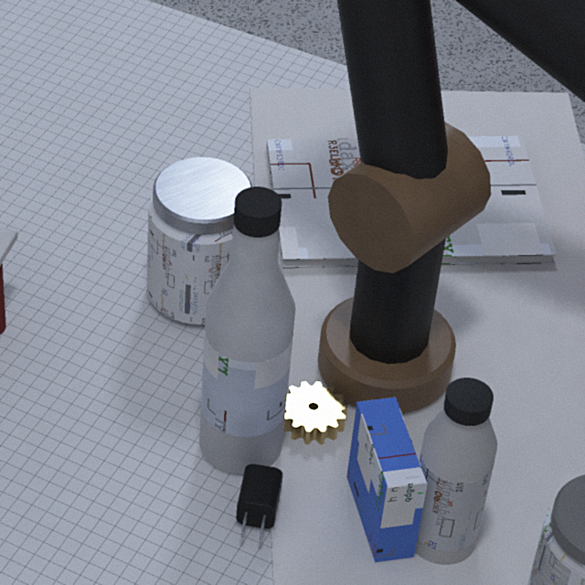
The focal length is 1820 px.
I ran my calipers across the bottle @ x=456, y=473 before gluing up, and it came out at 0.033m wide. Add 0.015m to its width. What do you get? 0.048m
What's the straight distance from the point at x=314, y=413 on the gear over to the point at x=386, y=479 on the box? 0.101m
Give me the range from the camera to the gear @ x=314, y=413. 0.962m
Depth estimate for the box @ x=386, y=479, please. 0.868m
